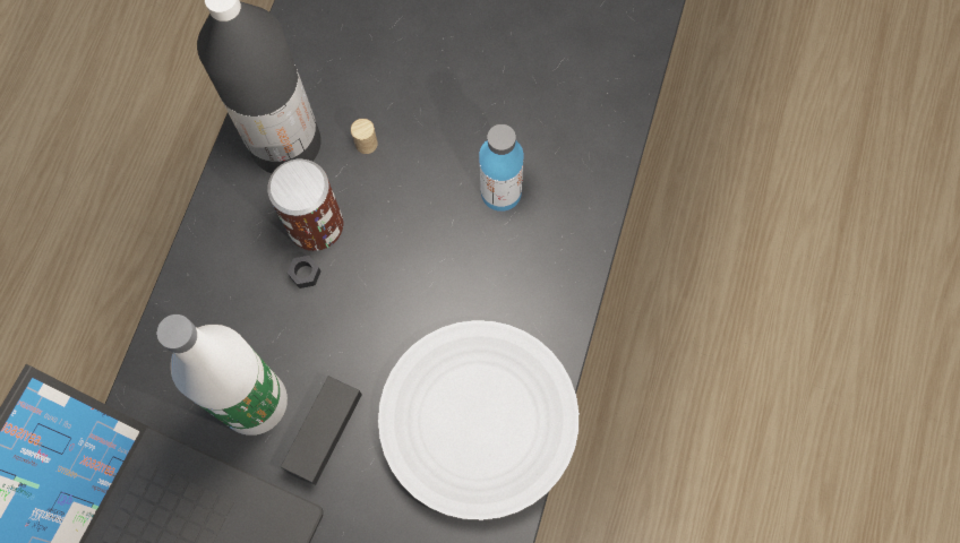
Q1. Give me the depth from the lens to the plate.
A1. approximately 1155 mm

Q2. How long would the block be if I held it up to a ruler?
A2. approximately 110 mm

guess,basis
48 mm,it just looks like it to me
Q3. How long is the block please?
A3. approximately 110 mm

